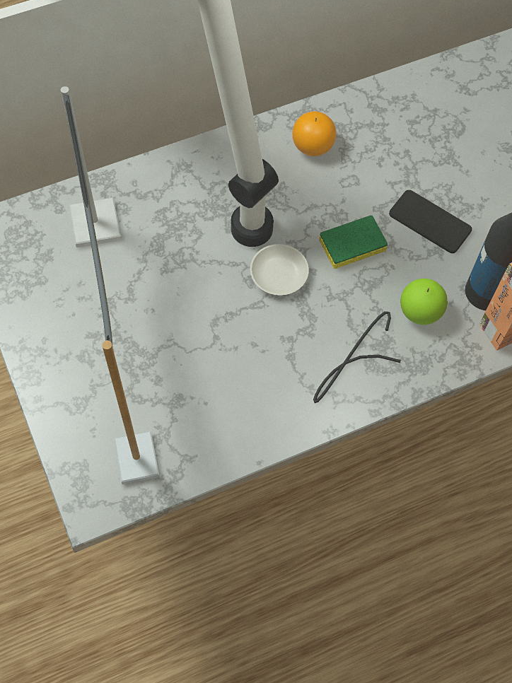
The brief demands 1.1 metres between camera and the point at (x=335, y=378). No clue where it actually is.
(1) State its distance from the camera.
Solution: around 1.67 metres
